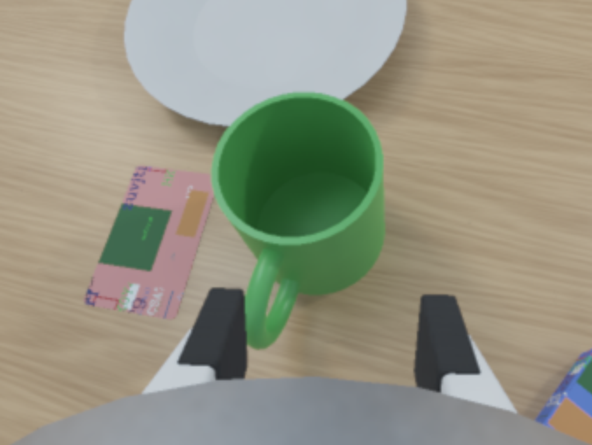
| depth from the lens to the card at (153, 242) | 30 cm |
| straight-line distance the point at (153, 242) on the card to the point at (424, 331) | 23 cm |
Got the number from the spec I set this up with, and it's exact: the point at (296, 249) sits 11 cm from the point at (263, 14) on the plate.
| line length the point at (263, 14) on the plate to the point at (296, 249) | 11 cm |
